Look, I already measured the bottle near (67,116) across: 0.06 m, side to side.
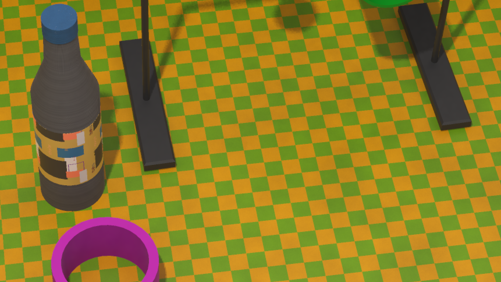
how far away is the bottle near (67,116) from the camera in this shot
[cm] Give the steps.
Real span = 6.0 cm (your figure)
Edges: (32, 110), (100, 105)
Span in pixels = √((100 − 32)² + (110 − 105)²) = 68 px
Focal length ≈ 1550 px
Depth = focal length × real span ÷ span in pixels = 1550 × 6.0 ÷ 68 = 136.8 cm
